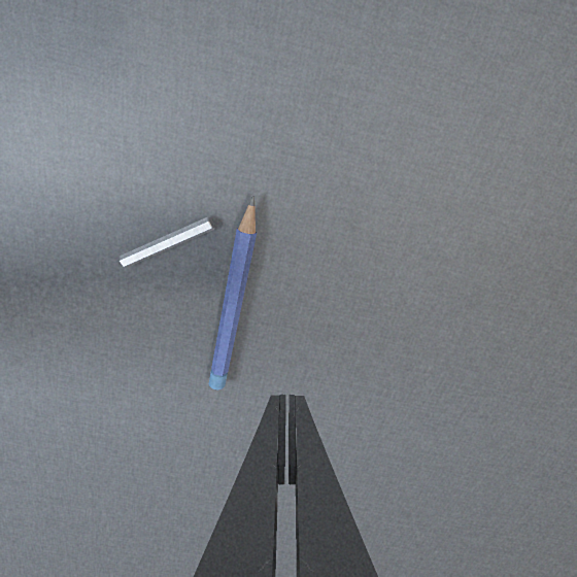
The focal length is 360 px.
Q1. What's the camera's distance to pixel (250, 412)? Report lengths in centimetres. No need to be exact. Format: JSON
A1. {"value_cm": 24}

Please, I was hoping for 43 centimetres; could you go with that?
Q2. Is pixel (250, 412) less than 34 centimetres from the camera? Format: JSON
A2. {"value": true}

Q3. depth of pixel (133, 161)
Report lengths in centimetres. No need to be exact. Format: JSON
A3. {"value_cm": 17}

